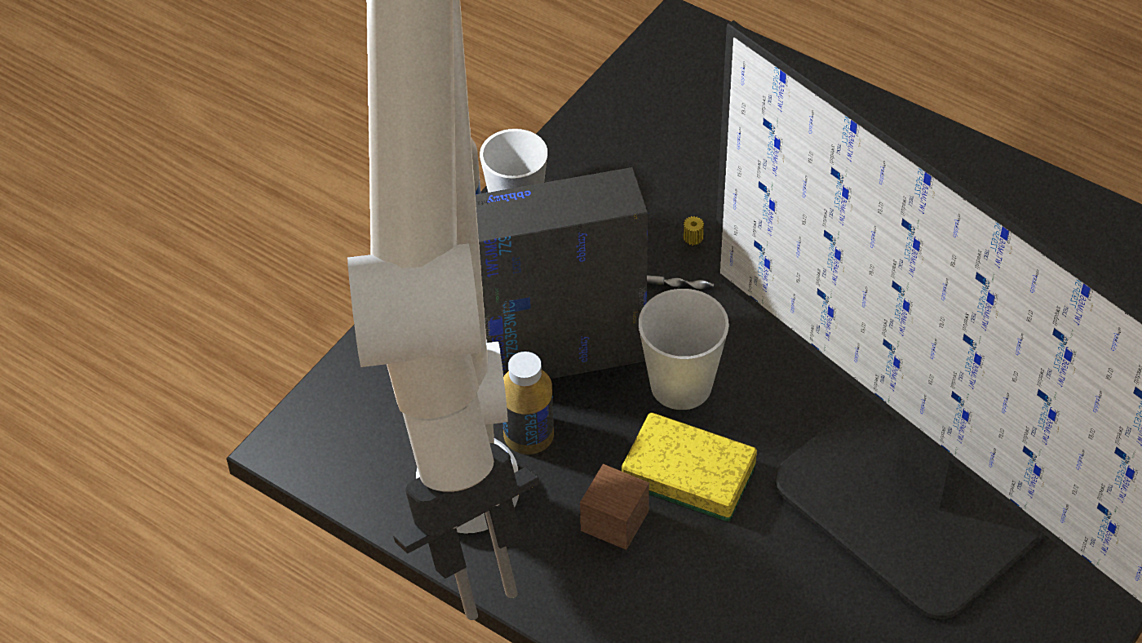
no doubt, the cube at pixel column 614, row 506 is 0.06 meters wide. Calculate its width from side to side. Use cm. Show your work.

Actual size ≈ 6.0 cm (given)
There's nothing to calculate: the width is 6.0 cm.
